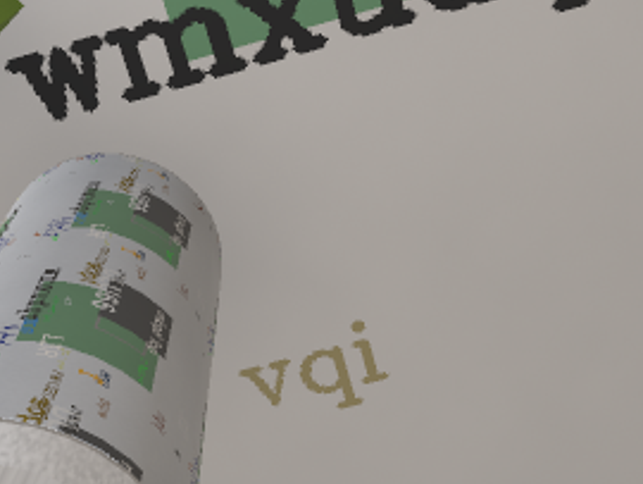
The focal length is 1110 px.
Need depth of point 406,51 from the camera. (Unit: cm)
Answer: 26 centimeters
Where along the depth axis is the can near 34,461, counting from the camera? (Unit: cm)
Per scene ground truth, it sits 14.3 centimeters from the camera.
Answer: 14.3 centimeters
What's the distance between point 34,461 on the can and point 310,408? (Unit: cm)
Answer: 15.4 centimeters
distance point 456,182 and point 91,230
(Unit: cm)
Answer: 9.8 centimeters
